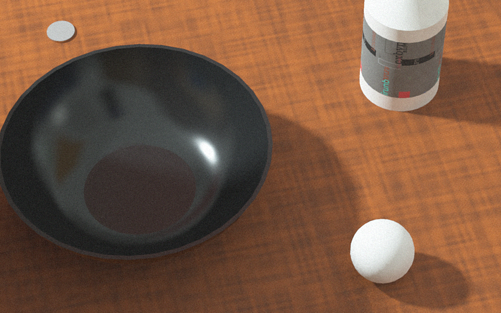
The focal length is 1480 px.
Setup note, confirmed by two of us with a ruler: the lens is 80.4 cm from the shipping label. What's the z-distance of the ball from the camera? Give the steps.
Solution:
Actual size ≈ 4.2 cm
Edge pixels: (359, 228), (405, 273)
Size in pixels = √((405 - 359)² + (273 - 228)²) = 64 px
Depth = focal length · actual size / size in pixels = 1480 · 4.2 / 64 = 97.1 cm
